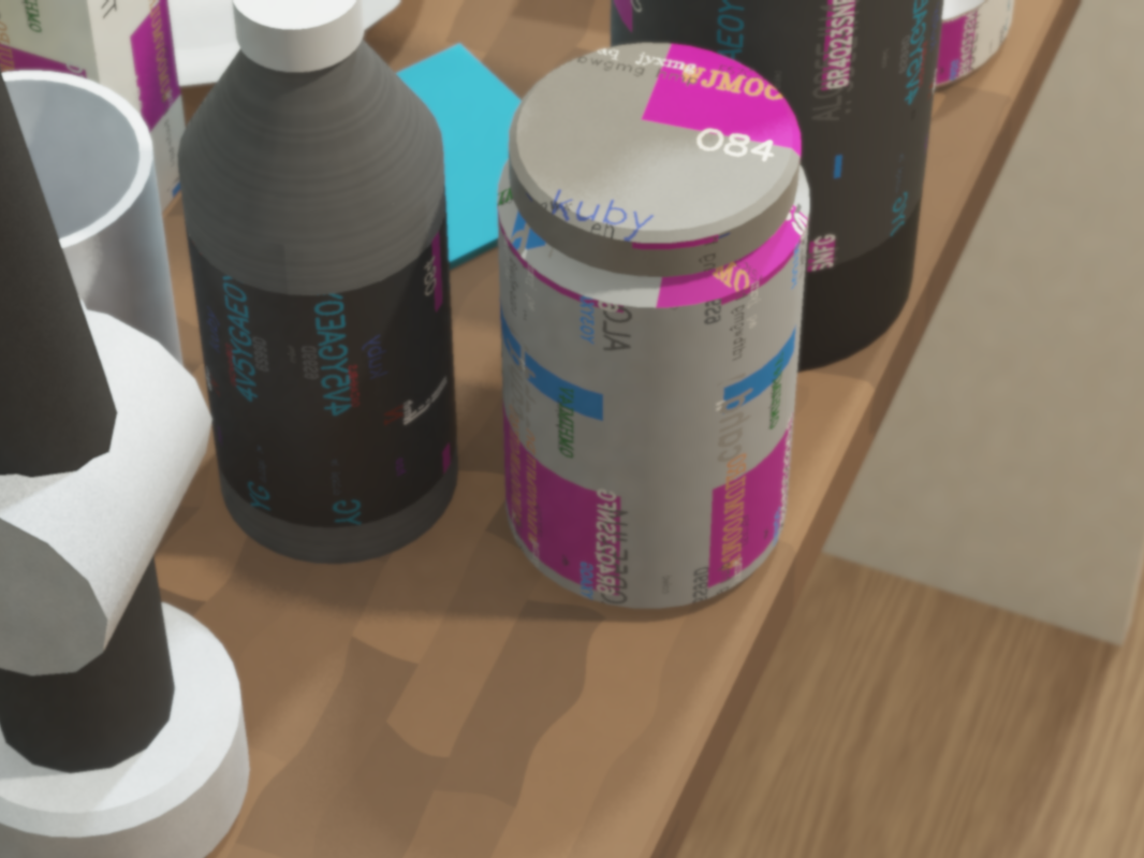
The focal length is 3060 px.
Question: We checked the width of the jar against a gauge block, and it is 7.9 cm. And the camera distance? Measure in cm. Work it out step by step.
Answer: Real size ≈ 7.9 cm (your figure)
Opposite edges: (500, 325), (800, 325)
Apparent size = 800 - 500 = 300 px
Depth = focal length · real size / apparent size = 3060 · 7.9 / 300 = 80.6 cm
